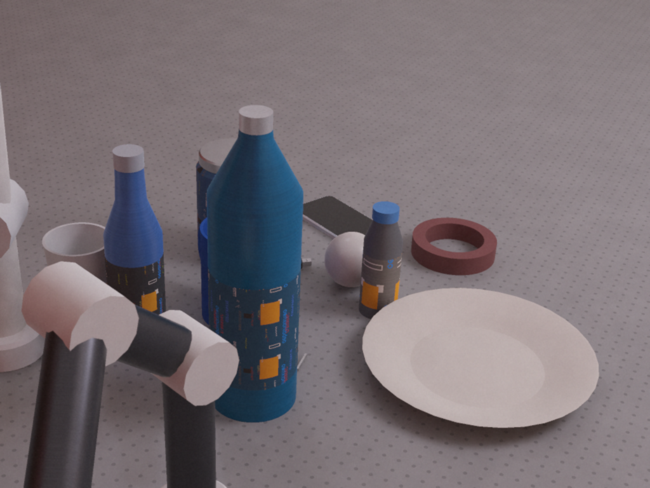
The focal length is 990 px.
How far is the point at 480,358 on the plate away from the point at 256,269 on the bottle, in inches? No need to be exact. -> 13
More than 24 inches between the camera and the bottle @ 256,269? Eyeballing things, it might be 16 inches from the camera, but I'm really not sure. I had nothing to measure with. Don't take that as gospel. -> Yes.
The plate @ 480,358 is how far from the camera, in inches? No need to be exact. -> 43
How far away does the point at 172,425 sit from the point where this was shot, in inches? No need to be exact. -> 30
